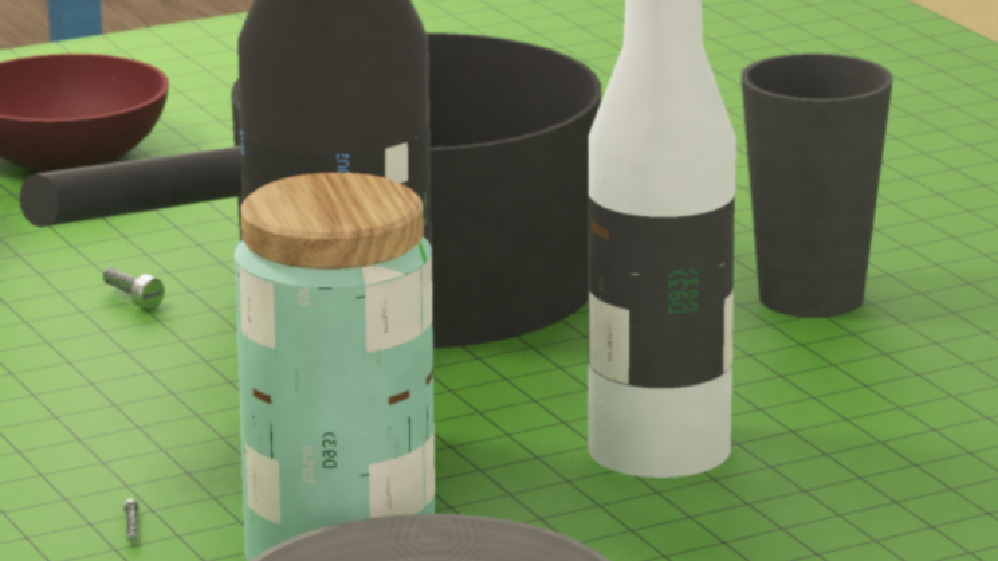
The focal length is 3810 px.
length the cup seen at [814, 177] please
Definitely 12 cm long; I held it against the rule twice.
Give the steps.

Actual size: about 12.0 cm (your figure)
No estimate is needed, so the answer is 12.0 cm.
